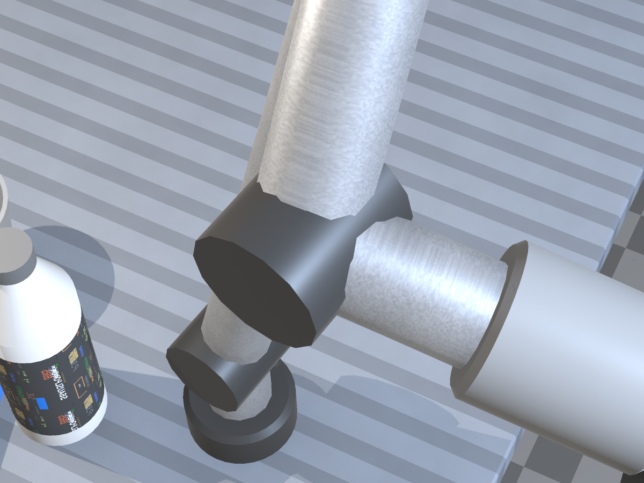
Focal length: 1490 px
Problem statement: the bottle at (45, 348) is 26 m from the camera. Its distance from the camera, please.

Roughly 0.855 m. The 26 m figure must have the wrong number or unit.

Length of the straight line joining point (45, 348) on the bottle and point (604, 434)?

0.428 m

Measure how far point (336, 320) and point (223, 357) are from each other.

0.163 m

